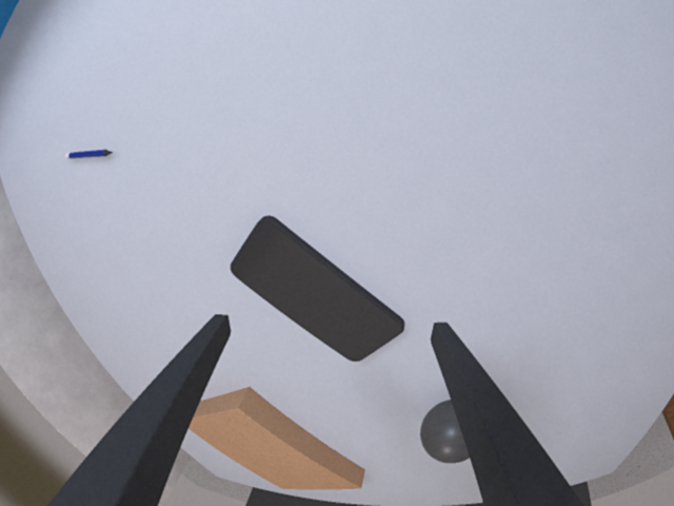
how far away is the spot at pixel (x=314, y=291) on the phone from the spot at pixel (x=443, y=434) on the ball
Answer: roughly 172 mm
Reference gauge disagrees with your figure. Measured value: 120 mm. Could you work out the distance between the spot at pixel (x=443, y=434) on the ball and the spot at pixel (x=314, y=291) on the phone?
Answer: It comes to 120 mm.
